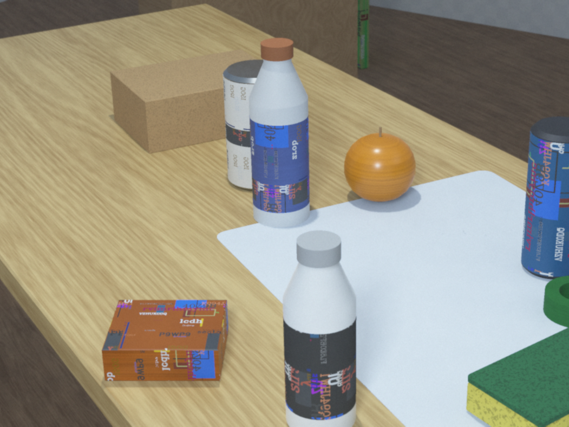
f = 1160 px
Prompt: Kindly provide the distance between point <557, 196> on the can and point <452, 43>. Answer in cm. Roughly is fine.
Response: 315 centimetres

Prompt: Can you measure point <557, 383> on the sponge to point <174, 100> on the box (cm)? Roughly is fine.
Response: 61 centimetres

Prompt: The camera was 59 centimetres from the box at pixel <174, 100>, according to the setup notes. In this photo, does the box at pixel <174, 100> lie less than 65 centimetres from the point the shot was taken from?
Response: yes

